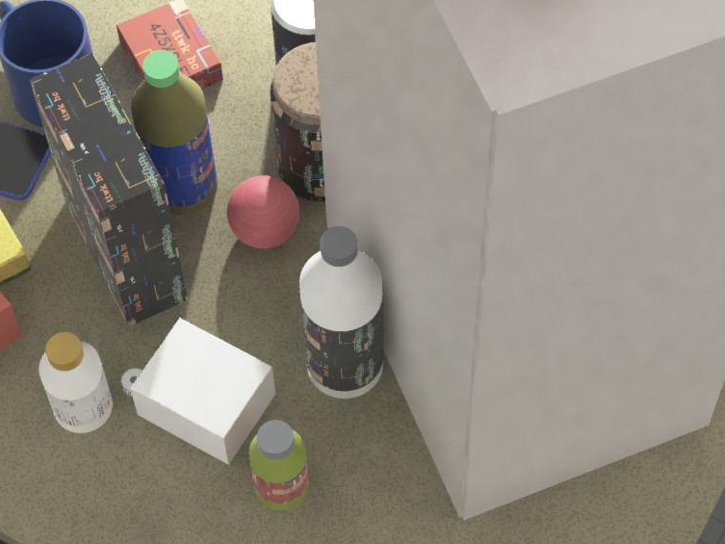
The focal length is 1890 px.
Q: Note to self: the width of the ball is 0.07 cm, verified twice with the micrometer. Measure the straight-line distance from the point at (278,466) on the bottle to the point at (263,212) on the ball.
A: Roughly 0.26 metres.
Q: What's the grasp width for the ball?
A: I think there's been a mix-up: it looks like 0.07 metres, not 0.07 cm.
